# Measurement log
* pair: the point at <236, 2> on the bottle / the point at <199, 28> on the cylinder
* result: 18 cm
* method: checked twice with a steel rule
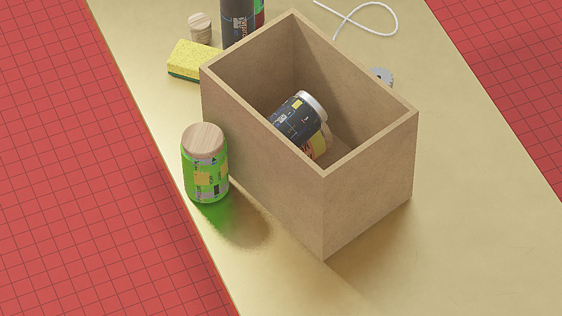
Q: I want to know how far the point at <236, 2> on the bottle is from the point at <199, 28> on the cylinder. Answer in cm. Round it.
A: 18
